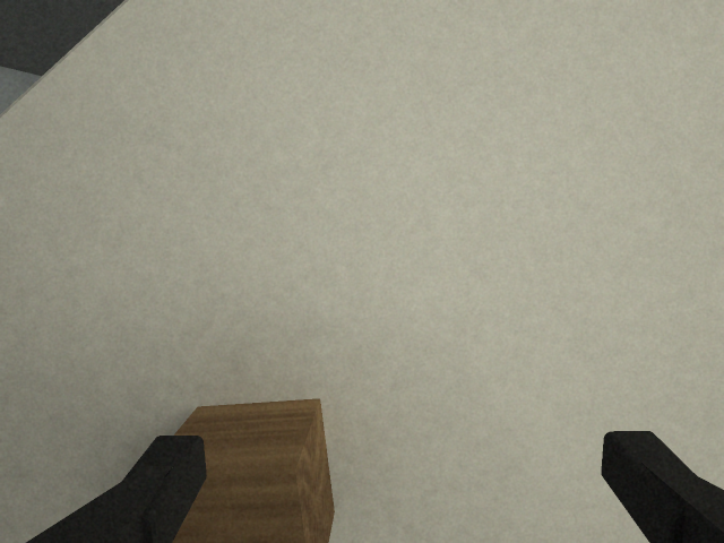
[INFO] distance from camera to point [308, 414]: 8 inches.
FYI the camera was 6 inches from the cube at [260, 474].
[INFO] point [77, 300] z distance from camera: 8 inches.
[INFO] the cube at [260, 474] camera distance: 6 inches.
